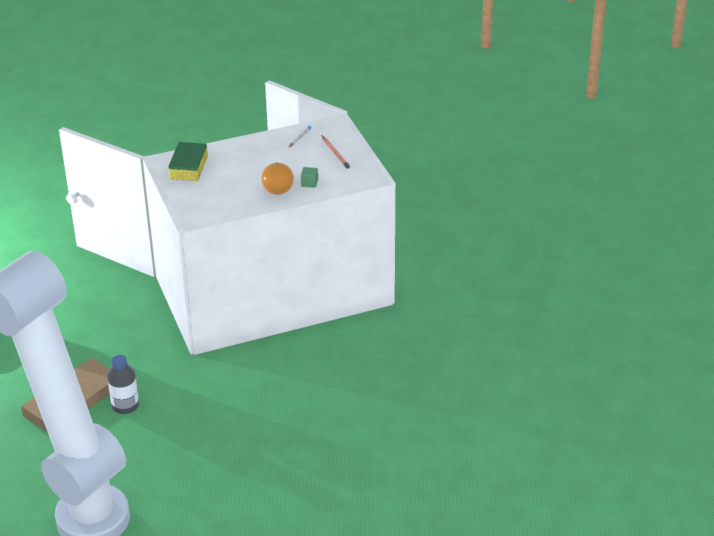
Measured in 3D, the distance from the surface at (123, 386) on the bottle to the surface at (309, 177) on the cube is 0.58 m.
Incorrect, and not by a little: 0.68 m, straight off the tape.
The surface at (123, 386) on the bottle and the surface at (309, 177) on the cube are 0.68 m apart.
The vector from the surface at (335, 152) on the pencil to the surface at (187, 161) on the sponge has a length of 0.38 m.
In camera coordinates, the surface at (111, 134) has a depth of 4.68 m.
